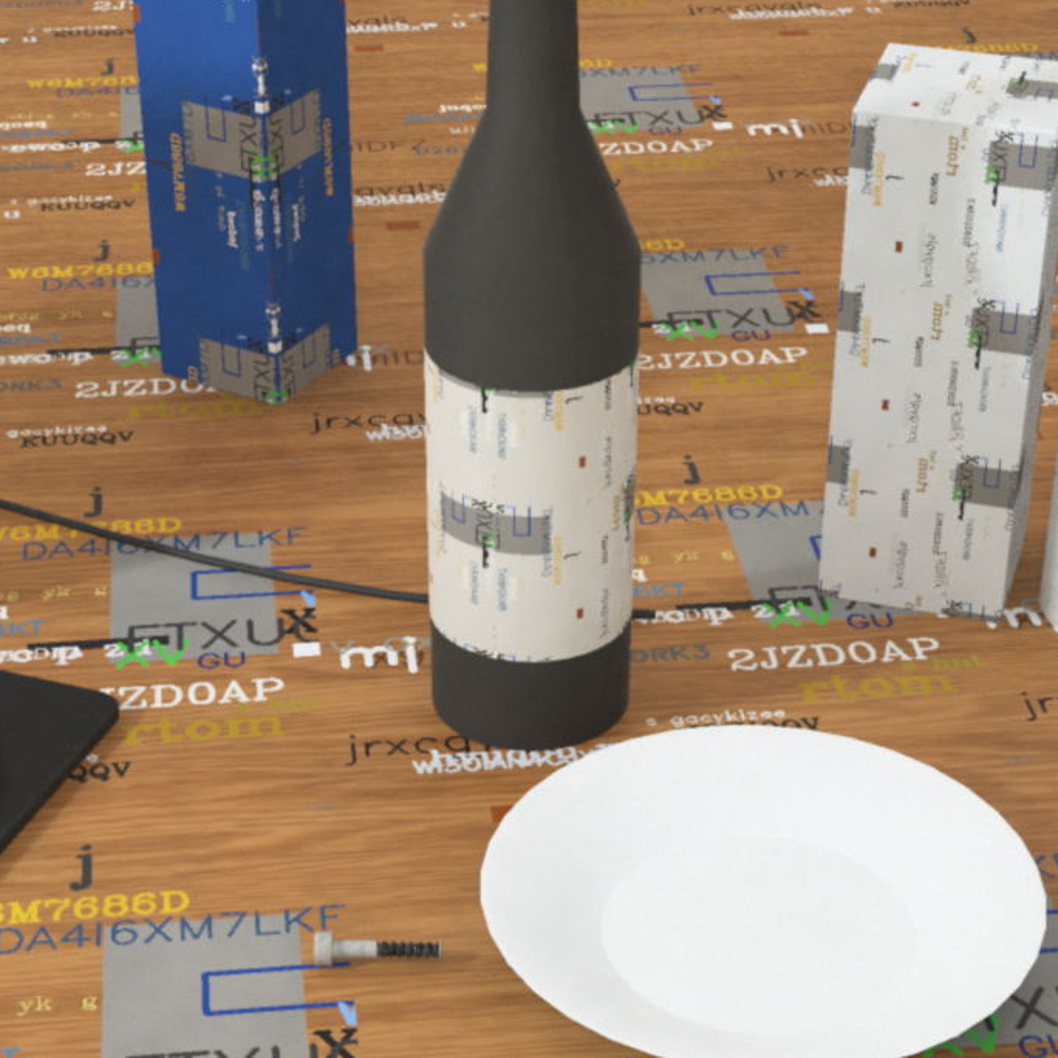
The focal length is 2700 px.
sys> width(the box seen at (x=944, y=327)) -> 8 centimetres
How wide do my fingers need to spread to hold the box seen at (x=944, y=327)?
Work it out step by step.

Physical span = 8.0 cm (your figure)
There's nothing to calculate: the width is 8.0 cm.
